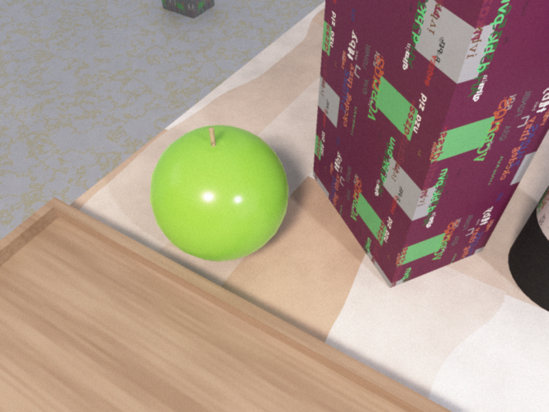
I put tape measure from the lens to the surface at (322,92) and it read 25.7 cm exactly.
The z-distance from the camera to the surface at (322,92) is 25.7 cm.
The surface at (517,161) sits 21.1 cm from the camera.
